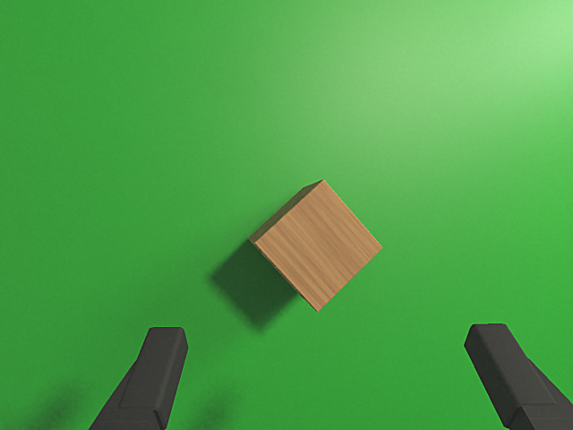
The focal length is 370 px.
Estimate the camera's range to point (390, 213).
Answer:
approx. 250mm
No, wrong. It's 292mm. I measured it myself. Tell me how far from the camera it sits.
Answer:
292mm
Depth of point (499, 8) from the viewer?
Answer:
approx. 312mm
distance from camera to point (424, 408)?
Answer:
approx. 295mm
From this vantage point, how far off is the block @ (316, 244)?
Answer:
approx. 222mm
